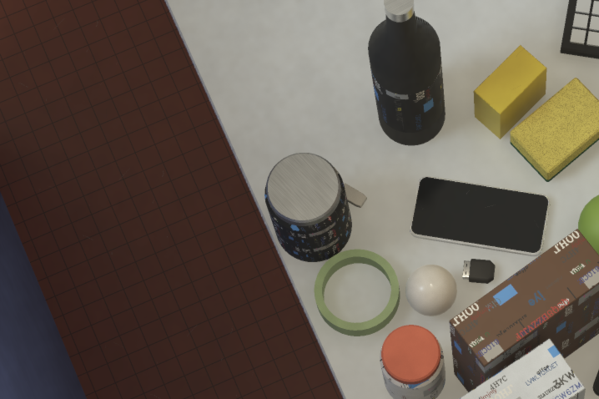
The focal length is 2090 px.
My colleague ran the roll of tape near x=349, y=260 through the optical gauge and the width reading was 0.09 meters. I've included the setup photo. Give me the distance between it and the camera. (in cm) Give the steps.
Physical size = 9.0 cm (as stated)
Opposite edges: (316, 301), (398, 283)
Size in the image = √((398 − 316)² + (301 − 283)²) = 84 px
Depth = focal length × physical size ÷ size in the image = 2090 × 9.0 ÷ 84 = 223.9 cm
